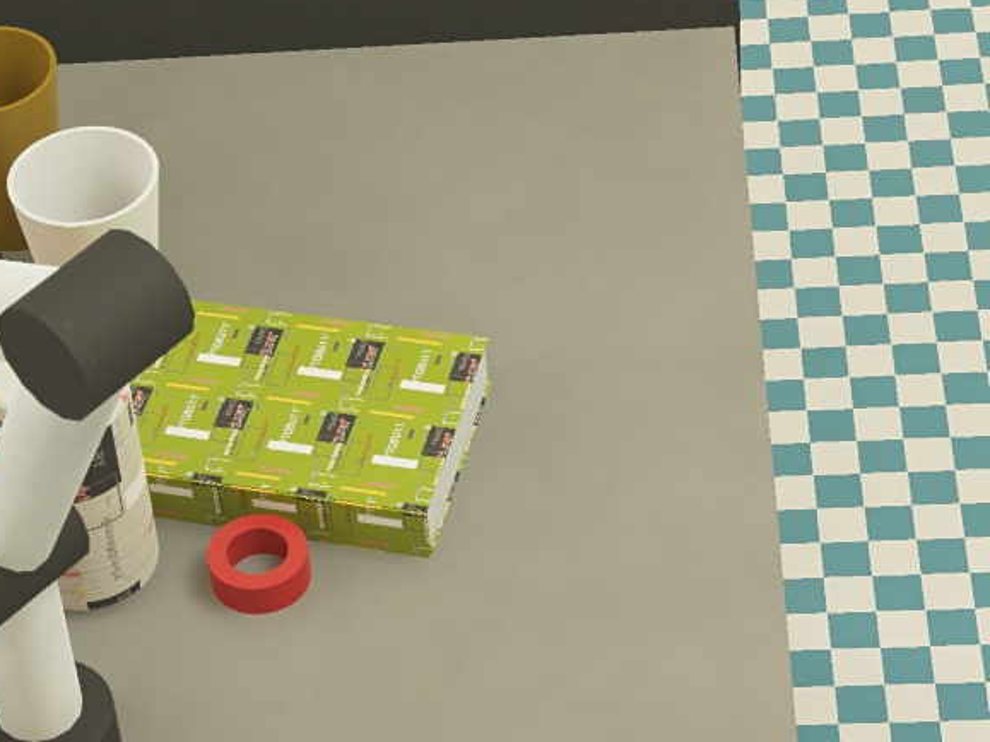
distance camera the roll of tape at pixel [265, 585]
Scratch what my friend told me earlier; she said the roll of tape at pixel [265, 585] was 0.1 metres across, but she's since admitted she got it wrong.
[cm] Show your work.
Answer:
True span ≈ 5.1 cm
Edge pixels: (209, 564), (310, 564)
Apparent span = 310 - 209 = 101 px
Focal length ≈ 3410 px
Distance = focal length · true span / apparent span = 3410 · 5.1 / 101 = 172.2 cm
